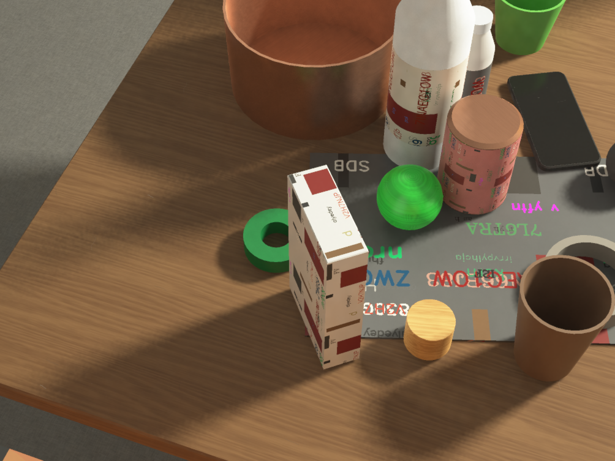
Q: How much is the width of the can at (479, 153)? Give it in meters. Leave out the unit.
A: 0.072
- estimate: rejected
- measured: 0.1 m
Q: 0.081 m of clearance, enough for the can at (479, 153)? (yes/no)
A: No
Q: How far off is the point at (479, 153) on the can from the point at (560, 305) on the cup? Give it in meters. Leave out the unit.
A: 0.224
